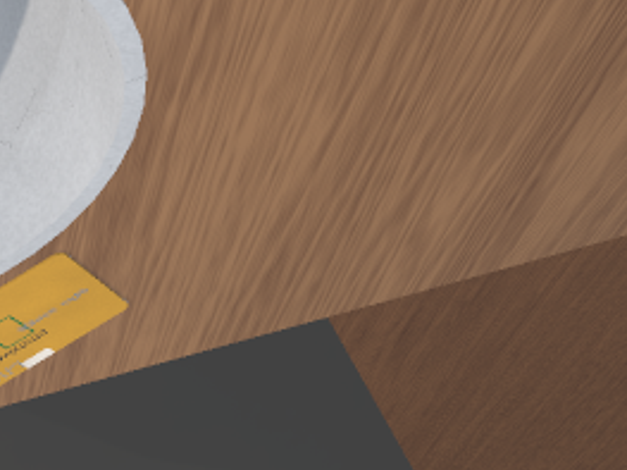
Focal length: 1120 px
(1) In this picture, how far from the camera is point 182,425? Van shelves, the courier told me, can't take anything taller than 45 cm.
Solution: 78.2 cm
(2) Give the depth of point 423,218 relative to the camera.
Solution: 45 cm
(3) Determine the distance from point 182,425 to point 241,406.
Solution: 4.7 cm
